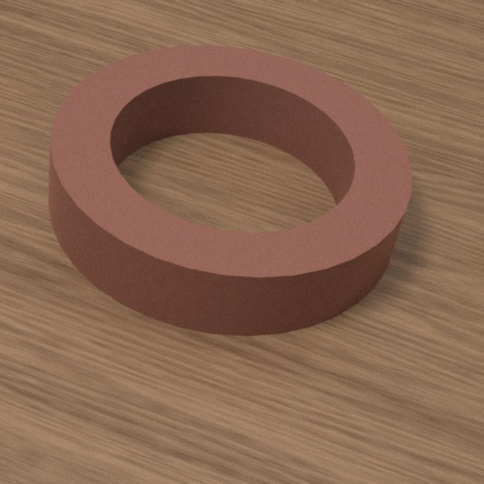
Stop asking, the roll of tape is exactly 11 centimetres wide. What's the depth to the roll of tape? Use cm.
32
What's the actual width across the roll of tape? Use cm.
11
